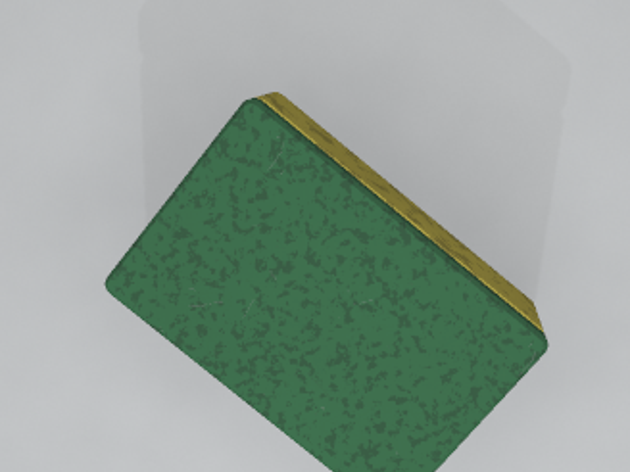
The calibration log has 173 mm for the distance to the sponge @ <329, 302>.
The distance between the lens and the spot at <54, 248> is 206 mm.
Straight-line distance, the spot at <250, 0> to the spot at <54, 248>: 63 mm.
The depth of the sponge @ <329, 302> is 173 mm.
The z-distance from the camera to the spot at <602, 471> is 201 mm.
